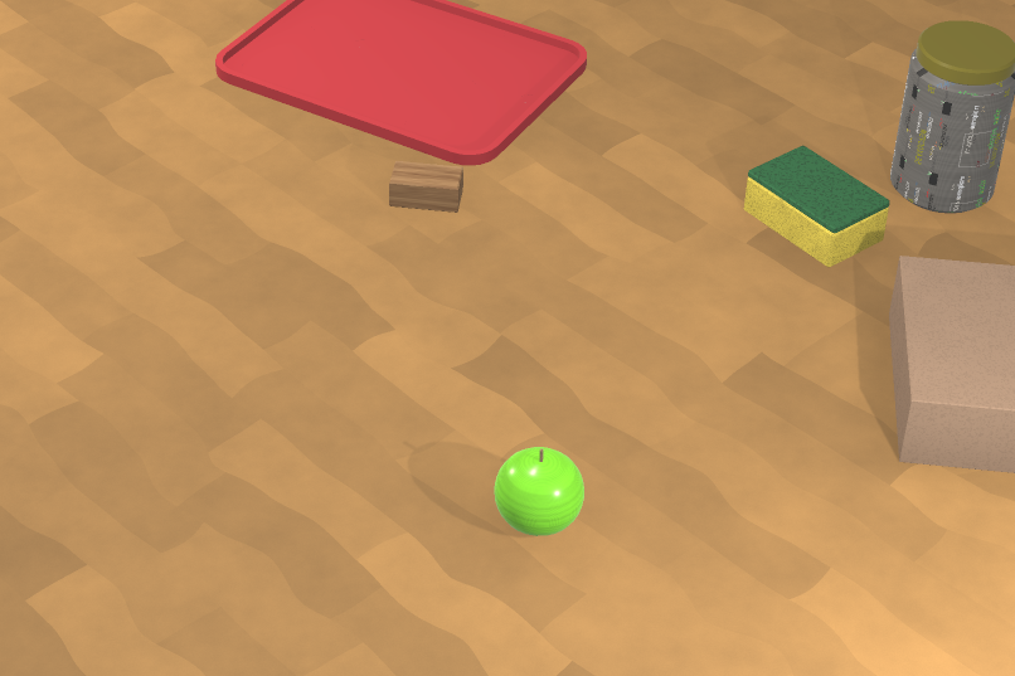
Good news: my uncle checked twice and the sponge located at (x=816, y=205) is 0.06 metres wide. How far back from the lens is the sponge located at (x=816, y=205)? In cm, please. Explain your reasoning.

True size ≈ 6.0 cm (your figure)
Opposite edges: (791, 241), (840, 169)
Size in the image = √((840 − 791)² + (241 − 169)²) = 87 px
Focal length ≈ 2100 px
Depth = focal length × true size ÷ size in the image = 2100 × 6.0 ÷ 87 = 144.8 cm
